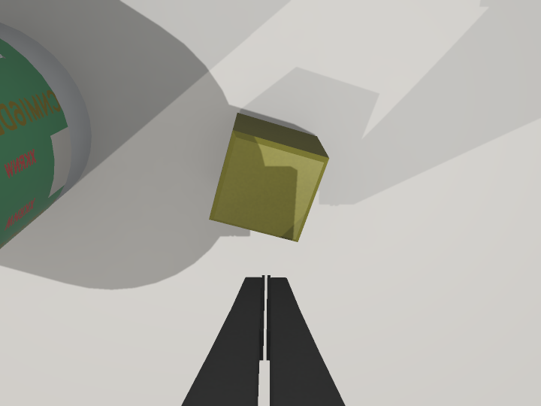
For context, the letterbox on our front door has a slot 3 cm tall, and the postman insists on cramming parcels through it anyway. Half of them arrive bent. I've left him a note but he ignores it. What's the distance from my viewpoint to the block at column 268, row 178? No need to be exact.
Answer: The range from the camera to the block at column 268, row 178 is 11 cm.
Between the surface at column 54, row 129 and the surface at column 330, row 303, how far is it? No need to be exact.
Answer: The segment joining the surface at column 330, row 303 and the surface at column 54, row 129 has a length of 11 cm.
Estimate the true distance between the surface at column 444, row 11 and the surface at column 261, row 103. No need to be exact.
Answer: In the real scene, the surface at column 444, row 11 and the surface at column 261, row 103 are separated by 6 cm, point to point.
